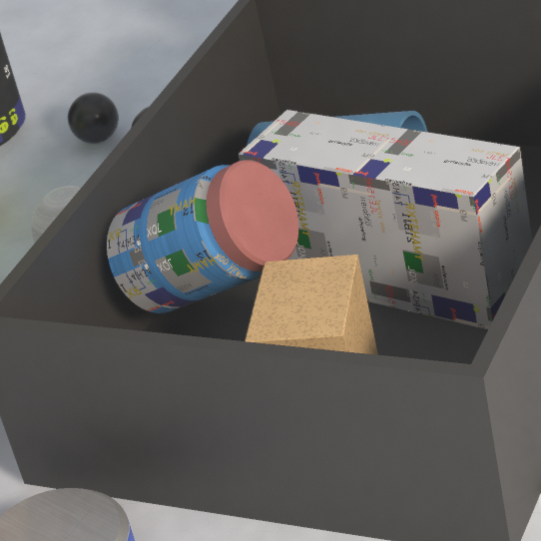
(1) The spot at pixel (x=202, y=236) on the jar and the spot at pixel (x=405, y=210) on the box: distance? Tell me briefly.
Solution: That's roughly 126 mm.
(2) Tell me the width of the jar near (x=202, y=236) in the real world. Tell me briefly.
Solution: 69 mm or so.
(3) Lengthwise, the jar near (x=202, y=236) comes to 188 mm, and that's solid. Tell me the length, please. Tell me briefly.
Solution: It's 188 mm long.
